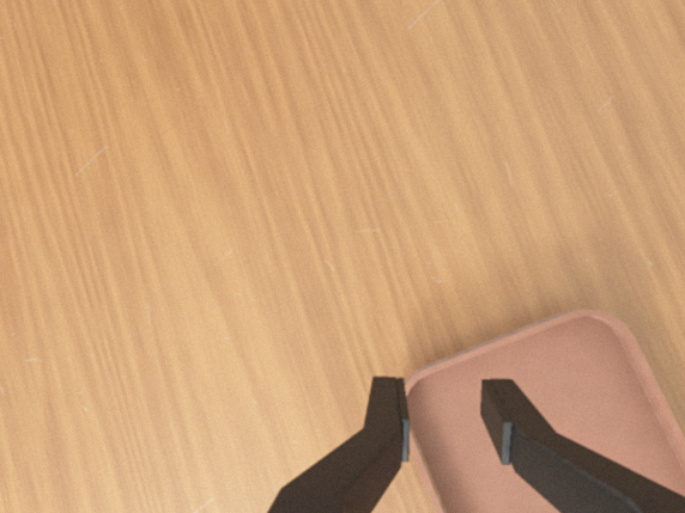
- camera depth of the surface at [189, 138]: 20 centimeters
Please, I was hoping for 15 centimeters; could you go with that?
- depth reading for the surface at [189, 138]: 20 centimeters
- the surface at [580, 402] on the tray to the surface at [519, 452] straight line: 7 centimeters
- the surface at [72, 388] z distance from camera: 20 centimeters
